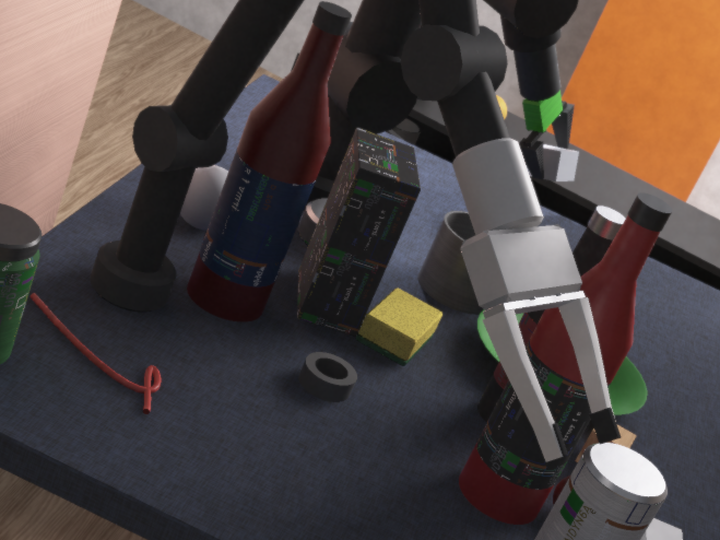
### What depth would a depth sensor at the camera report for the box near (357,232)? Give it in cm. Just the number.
128

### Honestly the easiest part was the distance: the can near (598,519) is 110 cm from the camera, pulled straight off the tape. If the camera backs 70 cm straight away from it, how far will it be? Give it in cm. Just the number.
180

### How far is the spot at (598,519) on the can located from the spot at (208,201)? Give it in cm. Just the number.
55

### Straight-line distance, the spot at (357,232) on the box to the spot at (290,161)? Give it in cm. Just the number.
12

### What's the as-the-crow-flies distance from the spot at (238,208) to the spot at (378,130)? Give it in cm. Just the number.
35

